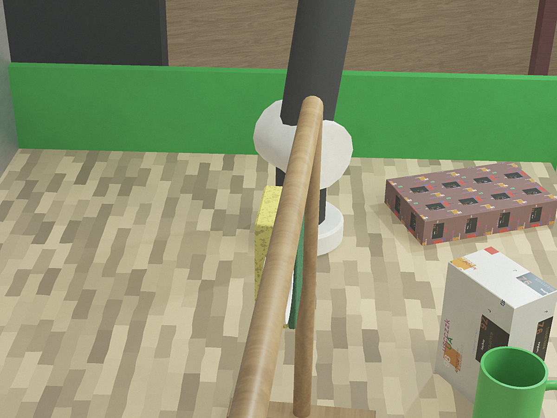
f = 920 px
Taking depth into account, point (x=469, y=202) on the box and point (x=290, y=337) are 38.2 centimeters apart.
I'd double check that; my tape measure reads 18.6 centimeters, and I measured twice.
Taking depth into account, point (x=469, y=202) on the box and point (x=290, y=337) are 18.6 centimeters apart.
